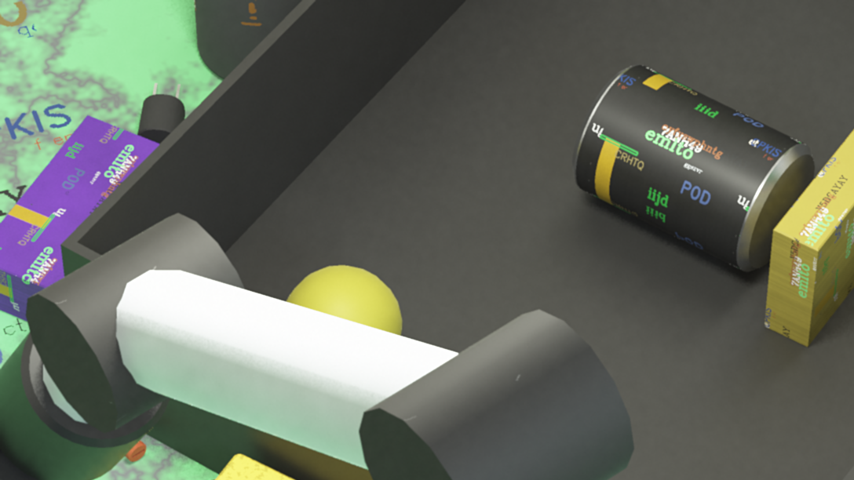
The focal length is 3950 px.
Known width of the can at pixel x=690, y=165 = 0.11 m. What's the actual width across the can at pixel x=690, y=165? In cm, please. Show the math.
True size ≈ 11.0 cm (from the question)
Answer: 11.0 cm
